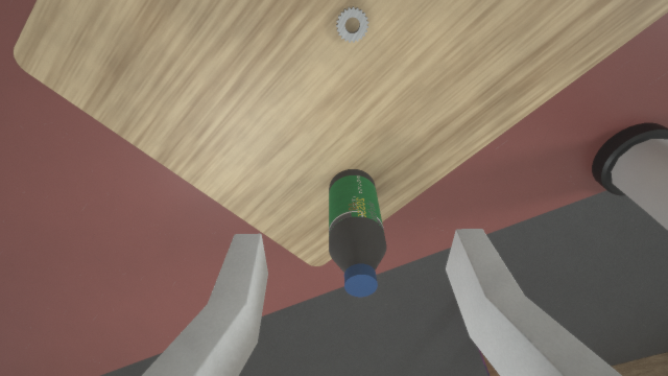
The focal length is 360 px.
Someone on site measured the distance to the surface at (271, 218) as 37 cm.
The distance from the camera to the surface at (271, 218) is 37 cm.
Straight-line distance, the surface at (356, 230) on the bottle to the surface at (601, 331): 184.2 cm.
